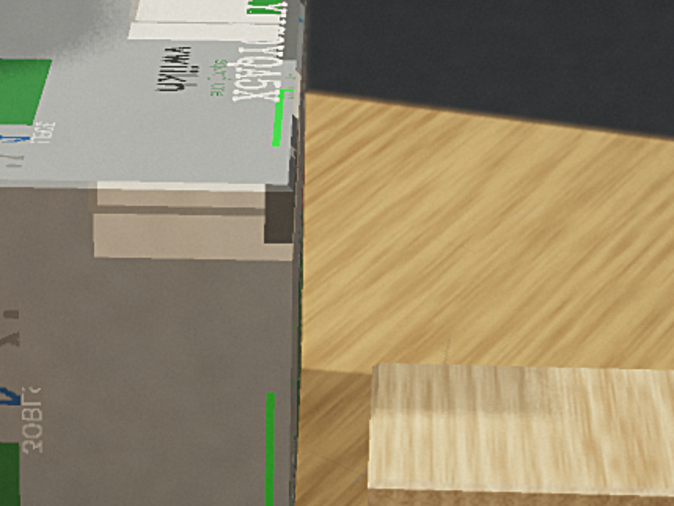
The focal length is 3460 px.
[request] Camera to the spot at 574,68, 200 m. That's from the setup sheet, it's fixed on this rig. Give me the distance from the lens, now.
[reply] About 4.143 m, going by the photo. Is 200 m a typo?
